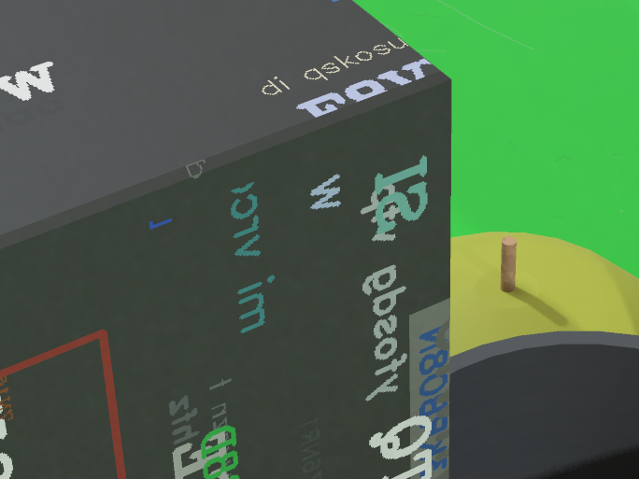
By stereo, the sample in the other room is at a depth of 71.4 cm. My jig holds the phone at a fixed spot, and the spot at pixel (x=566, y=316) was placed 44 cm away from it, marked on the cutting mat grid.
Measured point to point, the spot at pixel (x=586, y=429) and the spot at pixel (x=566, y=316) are 4.7 cm apart.
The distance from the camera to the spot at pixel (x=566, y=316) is 44 cm.
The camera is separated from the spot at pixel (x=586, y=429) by 39.8 cm.
